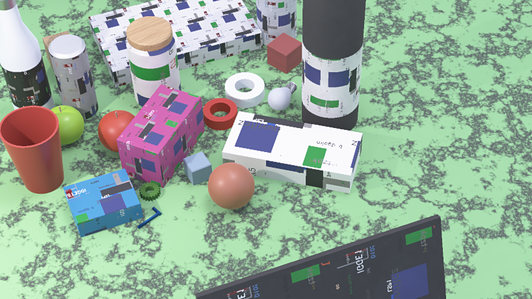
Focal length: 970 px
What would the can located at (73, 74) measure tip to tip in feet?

0.5 feet

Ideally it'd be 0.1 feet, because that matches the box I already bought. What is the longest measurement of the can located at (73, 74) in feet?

0.5 feet

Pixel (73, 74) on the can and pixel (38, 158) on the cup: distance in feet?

0.5 feet

